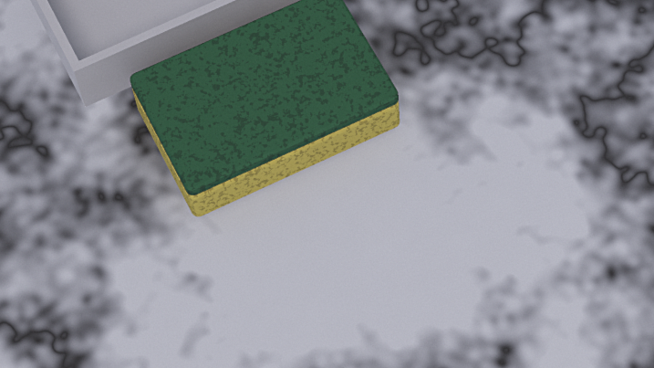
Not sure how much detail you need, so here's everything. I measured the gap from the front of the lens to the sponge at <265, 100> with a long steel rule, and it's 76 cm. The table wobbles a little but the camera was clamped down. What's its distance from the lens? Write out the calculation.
Distance from the camera = 76.0 cm (as stated)
There's nothing to calculate: the depth is 76.0 cm.
